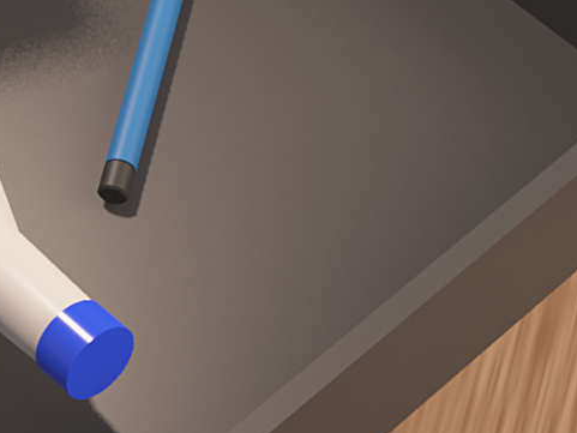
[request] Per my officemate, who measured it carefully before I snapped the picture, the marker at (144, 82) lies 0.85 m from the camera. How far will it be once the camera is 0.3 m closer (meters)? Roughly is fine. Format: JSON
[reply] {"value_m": 0.55}
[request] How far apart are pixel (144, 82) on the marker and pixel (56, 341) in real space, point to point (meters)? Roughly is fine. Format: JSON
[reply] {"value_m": 0.18}
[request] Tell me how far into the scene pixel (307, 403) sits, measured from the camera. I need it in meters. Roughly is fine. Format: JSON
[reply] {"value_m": 0.7}
